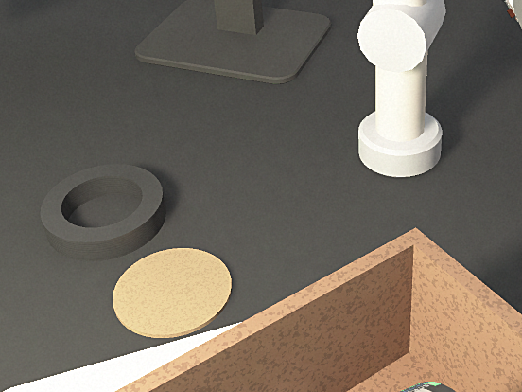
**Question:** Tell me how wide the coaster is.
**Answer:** 10 cm

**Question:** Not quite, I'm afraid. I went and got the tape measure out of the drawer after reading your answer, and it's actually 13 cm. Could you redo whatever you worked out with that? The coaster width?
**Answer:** 13 cm

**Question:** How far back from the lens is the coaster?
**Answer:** 92.4 cm

